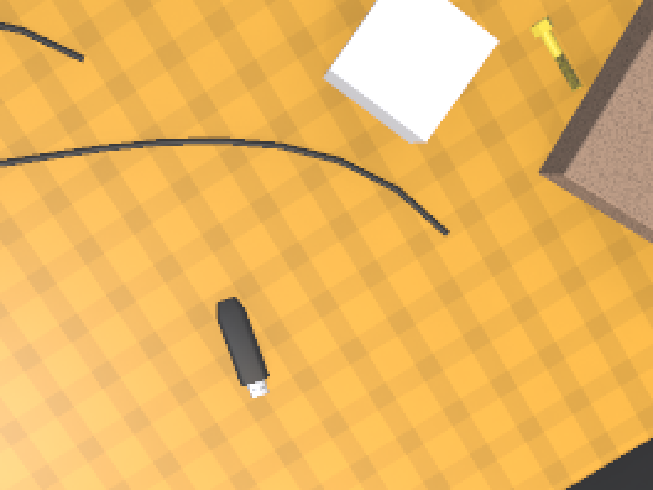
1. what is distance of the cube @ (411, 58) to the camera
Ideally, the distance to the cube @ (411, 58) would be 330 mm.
Roughly 410 mm from the viewpoint.
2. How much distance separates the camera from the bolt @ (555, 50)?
Depth: 453 mm.
